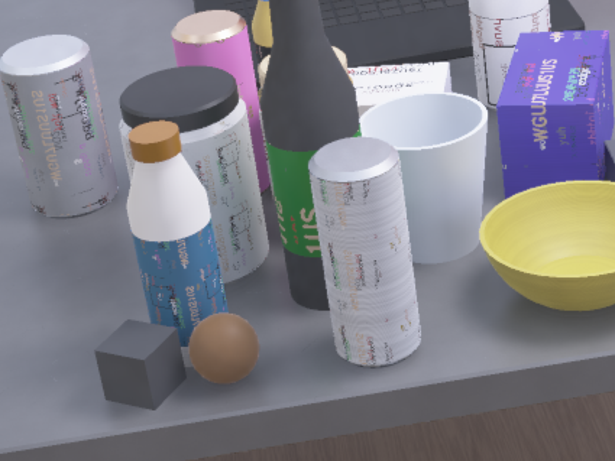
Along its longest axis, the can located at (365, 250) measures 14 cm.
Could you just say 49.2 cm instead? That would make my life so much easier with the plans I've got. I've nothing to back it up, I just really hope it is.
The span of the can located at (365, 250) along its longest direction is 14 cm.
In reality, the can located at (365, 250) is 5.2 cm wide.
